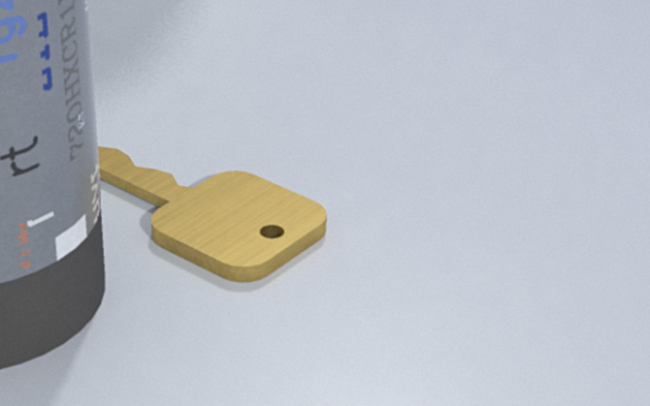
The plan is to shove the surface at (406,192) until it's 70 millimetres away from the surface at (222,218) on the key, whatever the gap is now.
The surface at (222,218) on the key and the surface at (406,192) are 34 millimetres apart.
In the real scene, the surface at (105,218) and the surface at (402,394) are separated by 64 millimetres, point to point.
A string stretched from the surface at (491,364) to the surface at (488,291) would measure 18 millimetres.
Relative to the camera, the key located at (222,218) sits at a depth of 256 millimetres.
